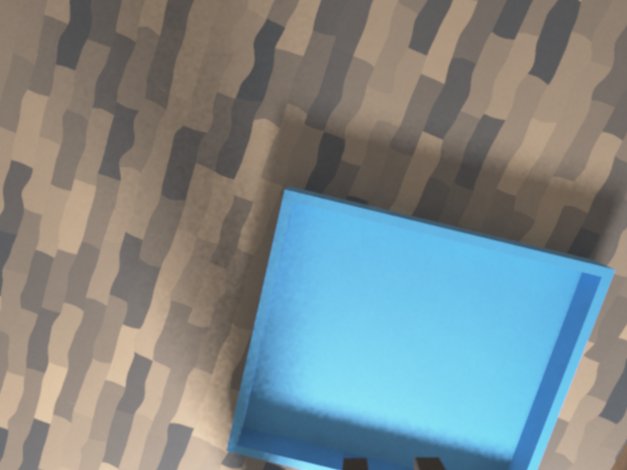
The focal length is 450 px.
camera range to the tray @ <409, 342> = 0.375 m.
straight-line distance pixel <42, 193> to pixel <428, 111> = 0.315 m.
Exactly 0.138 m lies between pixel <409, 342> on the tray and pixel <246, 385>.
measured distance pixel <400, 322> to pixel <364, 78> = 0.195 m.
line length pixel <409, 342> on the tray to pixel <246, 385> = 0.138 m.
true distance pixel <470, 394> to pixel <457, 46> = 0.279 m.
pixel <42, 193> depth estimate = 0.37 m.
